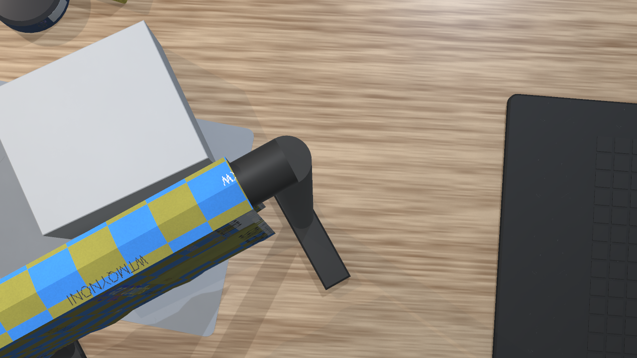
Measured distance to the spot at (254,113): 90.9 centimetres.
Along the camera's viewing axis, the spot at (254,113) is 90.9 centimetres out.
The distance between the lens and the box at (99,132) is 80.9 centimetres.
